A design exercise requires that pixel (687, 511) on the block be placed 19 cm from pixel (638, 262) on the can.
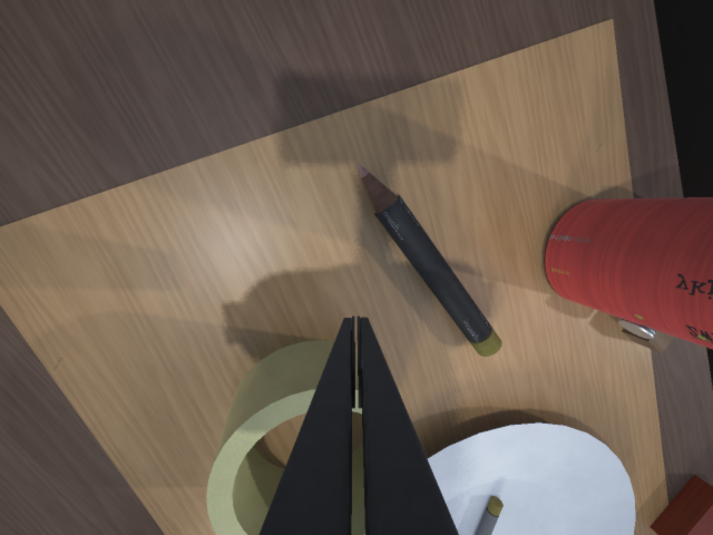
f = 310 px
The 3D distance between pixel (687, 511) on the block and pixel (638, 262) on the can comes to 29 cm.
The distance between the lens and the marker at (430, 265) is 17 cm.
